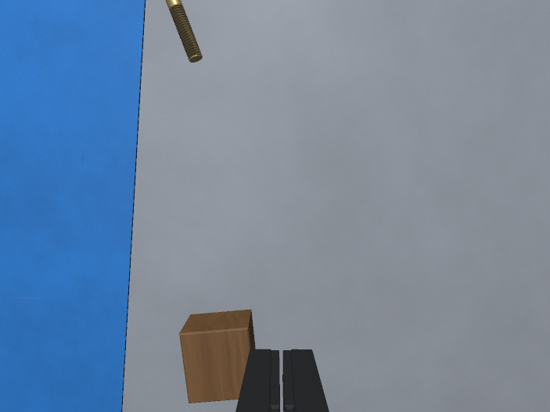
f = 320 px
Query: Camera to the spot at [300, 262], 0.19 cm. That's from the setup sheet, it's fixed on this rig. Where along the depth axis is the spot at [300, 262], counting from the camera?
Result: It looks closer to 0.19 meters, so I'd double-check that 0.19 cm.
